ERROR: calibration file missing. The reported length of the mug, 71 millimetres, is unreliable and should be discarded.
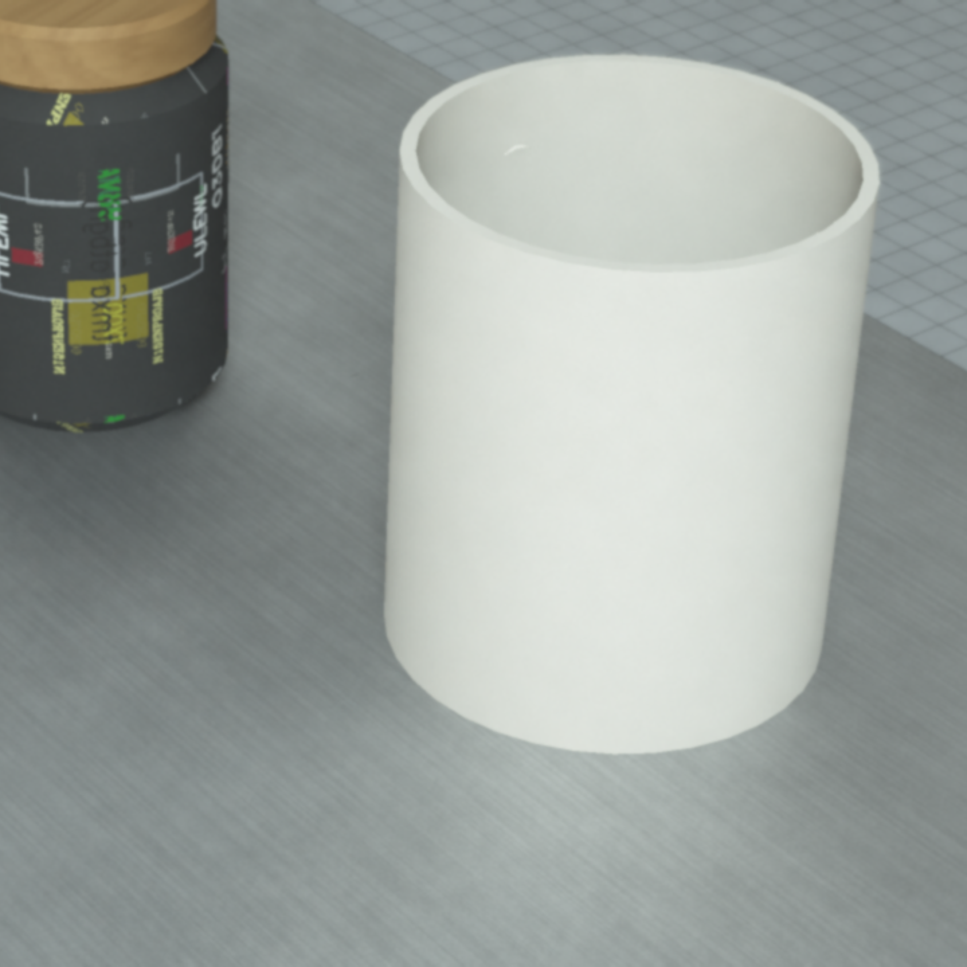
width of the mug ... 88 millimetres
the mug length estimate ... 139 millimetres
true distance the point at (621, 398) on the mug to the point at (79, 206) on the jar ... 153 millimetres
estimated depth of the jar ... 686 millimetres
